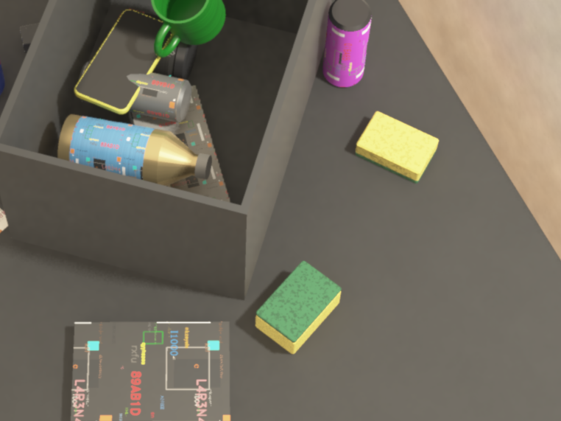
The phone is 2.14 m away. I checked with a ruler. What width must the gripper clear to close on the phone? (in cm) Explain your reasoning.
Depth = 214.0 cm (from the question)
Endpoints: (100, 47), (144, 74)
Apparent span = √((144 − 100)² + (74 − 47)²) = 52 px
Focal length ≈ 1580 px
Actual span = depth × apparent span / focal length = 214.0 × 52 / 1580 = 7.0 cm
